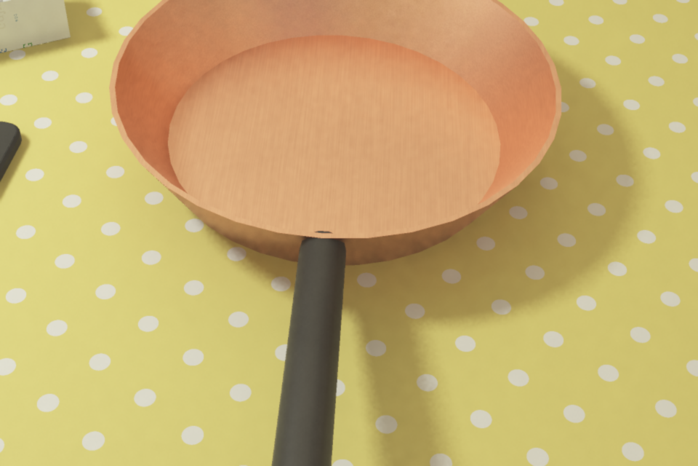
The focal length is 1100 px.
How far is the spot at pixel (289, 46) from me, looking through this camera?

671 mm.

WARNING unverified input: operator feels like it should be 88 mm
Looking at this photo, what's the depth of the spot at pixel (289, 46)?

671 mm.

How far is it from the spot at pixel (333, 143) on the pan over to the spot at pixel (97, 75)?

153 mm.

